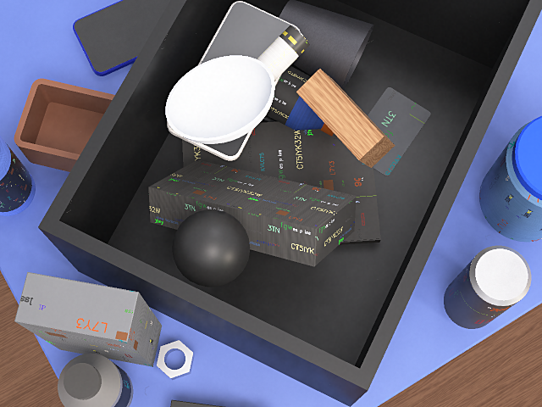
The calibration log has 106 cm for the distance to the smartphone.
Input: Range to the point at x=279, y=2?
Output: about 101 cm
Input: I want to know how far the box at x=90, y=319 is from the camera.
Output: about 75 cm
